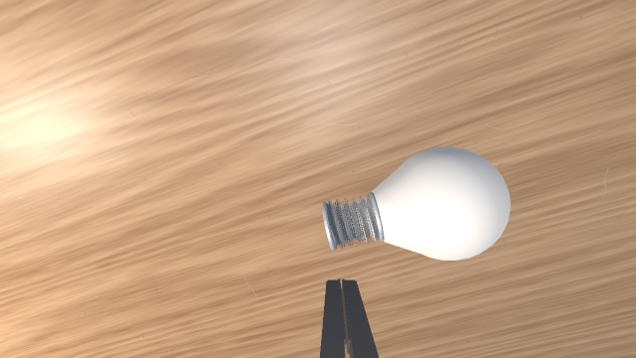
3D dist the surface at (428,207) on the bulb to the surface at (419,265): 0.093 m.
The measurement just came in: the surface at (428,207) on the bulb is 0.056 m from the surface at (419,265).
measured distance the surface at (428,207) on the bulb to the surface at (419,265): 0.056 m.
